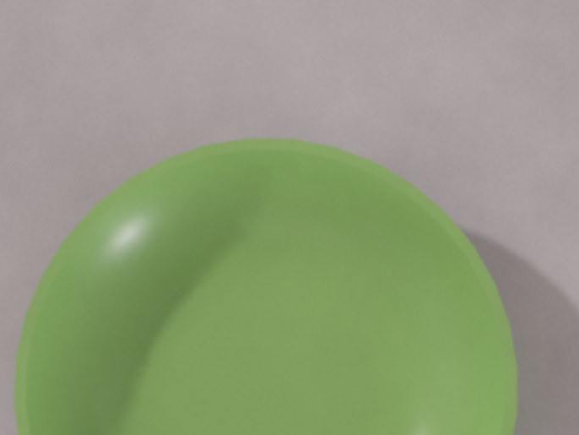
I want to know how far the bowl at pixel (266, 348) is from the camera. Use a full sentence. The depth of the bowl at pixel (266, 348) is 0.507 metres.
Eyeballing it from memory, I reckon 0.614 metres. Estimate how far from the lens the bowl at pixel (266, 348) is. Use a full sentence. The distance from the camera to the bowl at pixel (266, 348) is 0.507 metres.
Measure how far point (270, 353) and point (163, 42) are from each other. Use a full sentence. The segment joining point (270, 353) and point (163, 42) has a length of 0.088 metres.
